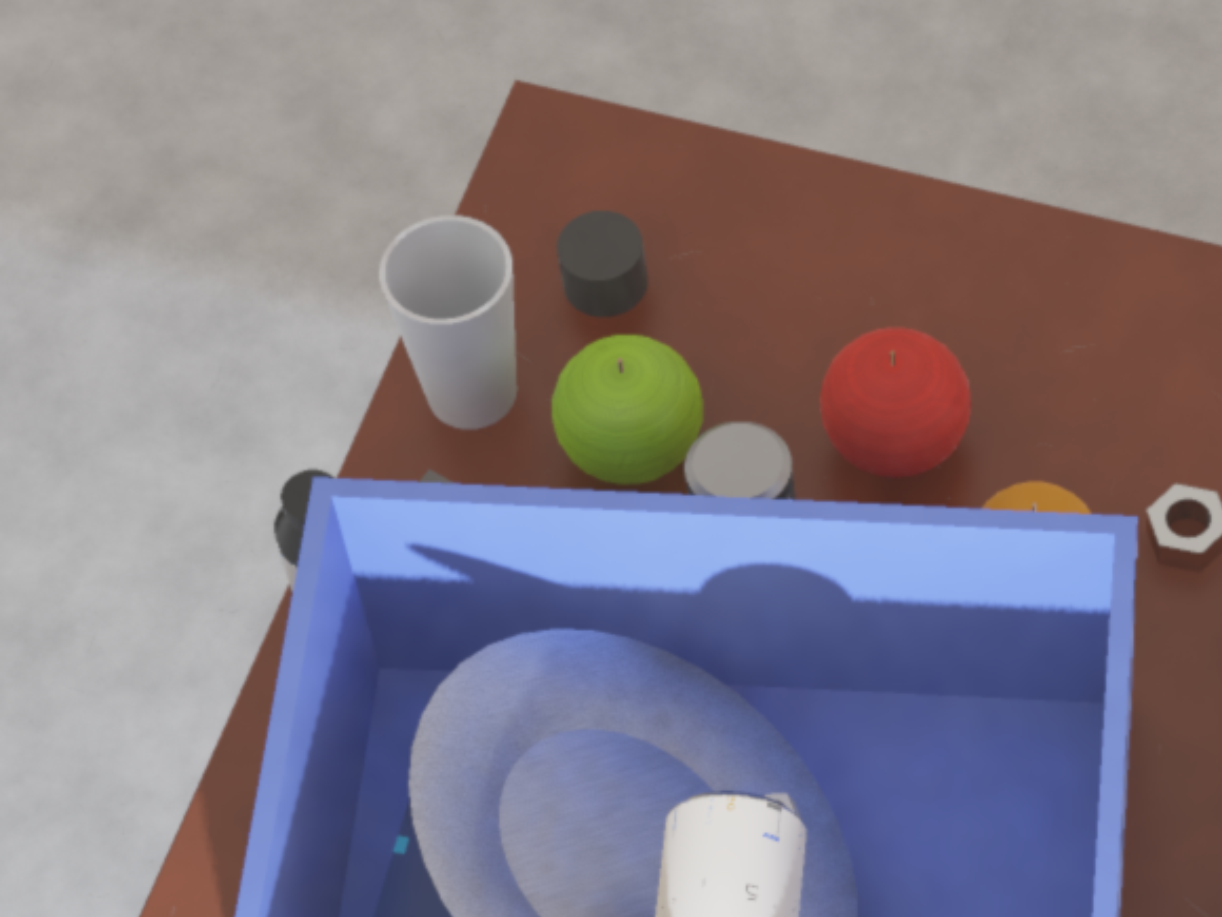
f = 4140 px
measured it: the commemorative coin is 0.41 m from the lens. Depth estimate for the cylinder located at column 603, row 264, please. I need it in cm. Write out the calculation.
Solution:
Actual size ≈ 4.4 cm
Endpoints: (562, 270), (643, 257)
Size in pixels = √((643 - 562)² + (270 - 257)²) = 82 px
Depth = focal length × actual size / size in pixels = 4140 × 4.4 / 82 = 222.1 cm
